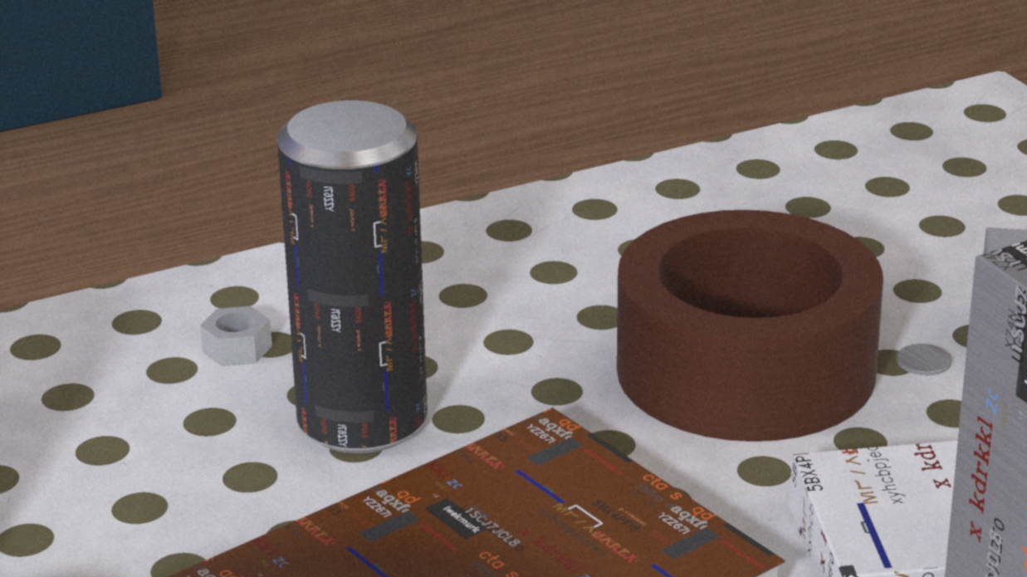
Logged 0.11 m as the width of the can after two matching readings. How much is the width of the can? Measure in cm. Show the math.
Real size = 11.0 cm (your figure)
There's nothing to calculate: the width is 11.0 cm.
